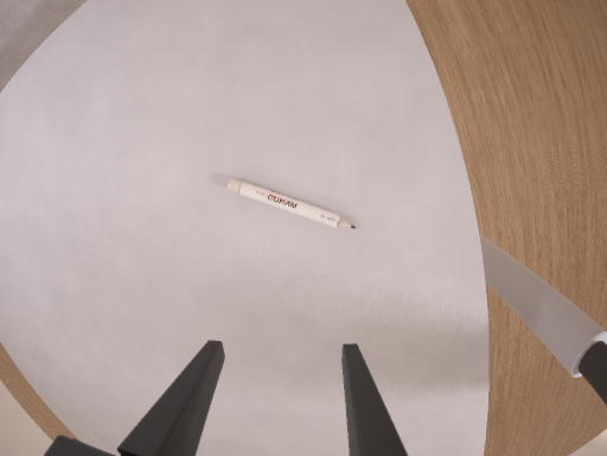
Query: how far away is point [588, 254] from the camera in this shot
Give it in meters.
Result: 1.212 meters
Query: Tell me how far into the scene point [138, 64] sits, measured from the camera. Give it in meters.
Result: 0.224 meters
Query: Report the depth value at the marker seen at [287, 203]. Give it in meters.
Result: 0.246 meters
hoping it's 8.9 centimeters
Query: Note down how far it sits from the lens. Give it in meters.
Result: 0.246 meters
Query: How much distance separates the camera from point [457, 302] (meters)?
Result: 0.28 meters
